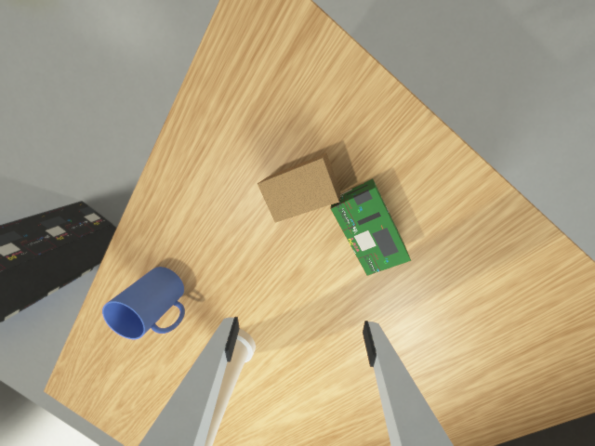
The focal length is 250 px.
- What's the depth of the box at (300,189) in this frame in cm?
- 34.8 centimeters
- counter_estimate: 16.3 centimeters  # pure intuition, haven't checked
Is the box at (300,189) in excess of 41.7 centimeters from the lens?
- no
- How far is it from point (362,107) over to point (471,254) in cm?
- 27.8 centimeters
